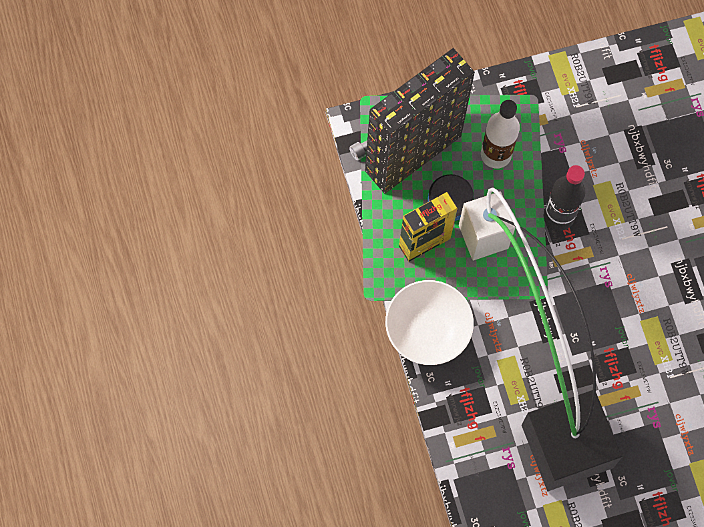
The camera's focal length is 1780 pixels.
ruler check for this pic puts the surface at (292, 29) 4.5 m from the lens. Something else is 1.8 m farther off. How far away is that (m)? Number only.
6.3
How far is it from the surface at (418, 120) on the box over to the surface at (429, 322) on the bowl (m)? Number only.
0.4
